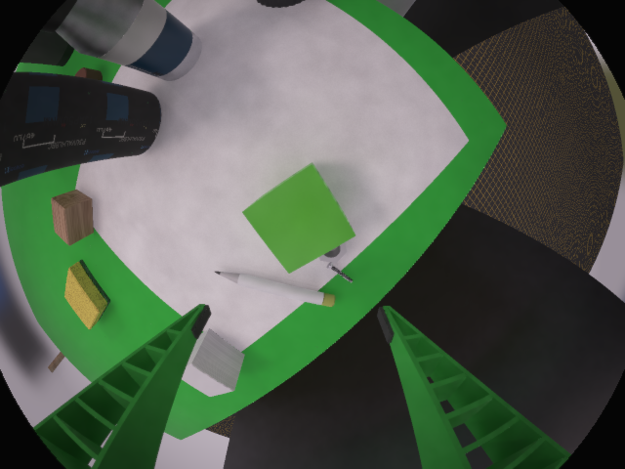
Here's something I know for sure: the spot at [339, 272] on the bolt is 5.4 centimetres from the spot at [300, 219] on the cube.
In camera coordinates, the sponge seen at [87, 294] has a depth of 11.8 centimetres.
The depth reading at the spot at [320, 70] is 8.4 centimetres.
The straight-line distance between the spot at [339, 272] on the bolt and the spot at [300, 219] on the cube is 5.4 centimetres.
